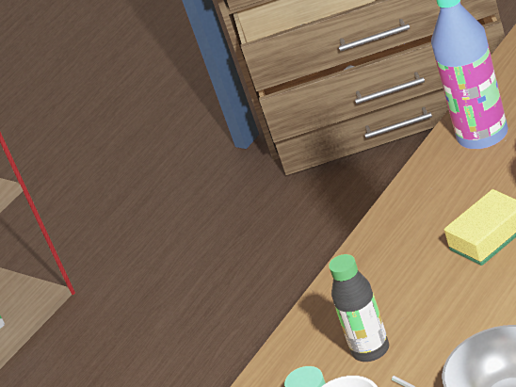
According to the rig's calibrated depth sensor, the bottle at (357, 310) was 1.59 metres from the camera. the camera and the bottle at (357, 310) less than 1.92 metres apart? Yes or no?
Yes.

